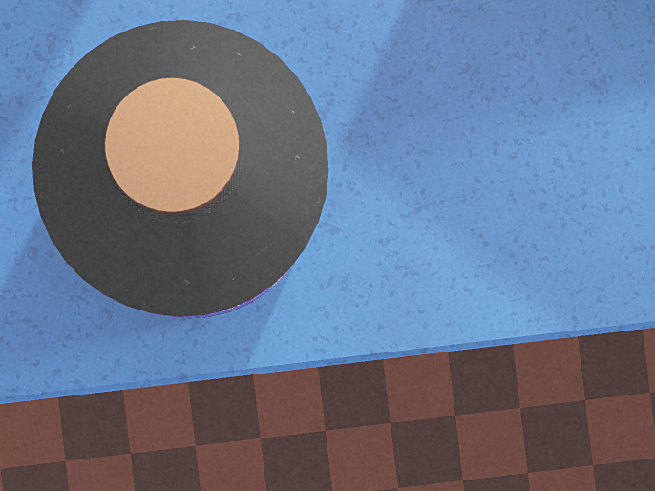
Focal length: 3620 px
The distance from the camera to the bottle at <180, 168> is 0.811 m.
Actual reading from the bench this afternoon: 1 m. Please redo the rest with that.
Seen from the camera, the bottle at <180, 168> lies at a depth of 1 m.
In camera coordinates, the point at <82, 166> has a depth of 1.1 m.
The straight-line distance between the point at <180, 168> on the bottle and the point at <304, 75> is 0.377 m.
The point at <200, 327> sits 1.37 m from the camera.
